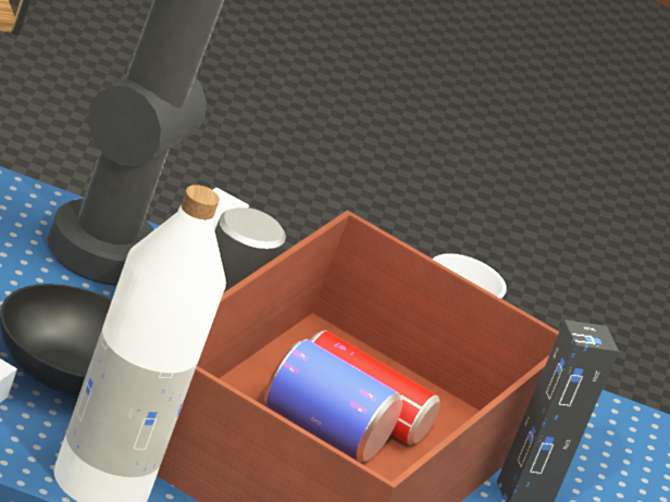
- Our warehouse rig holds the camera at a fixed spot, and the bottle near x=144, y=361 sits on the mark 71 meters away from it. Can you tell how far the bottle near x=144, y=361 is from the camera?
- About 3.42 meters, going by the photo. Is 71 meters a typo?
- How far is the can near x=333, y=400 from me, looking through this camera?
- Maybe 3.66 meters.
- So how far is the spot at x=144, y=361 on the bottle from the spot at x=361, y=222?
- The distance is about 0.47 meters.
